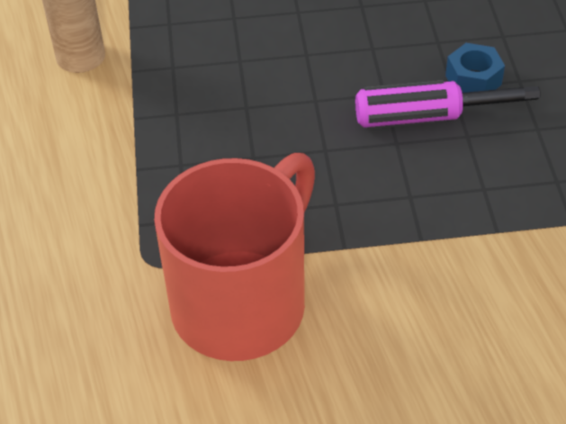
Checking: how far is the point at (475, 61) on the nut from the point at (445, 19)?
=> 0.055m.
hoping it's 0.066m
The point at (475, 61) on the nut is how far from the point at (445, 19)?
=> 0.055m.
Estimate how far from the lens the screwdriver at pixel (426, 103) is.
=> 0.694m.
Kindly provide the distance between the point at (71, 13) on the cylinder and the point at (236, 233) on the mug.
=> 0.193m.
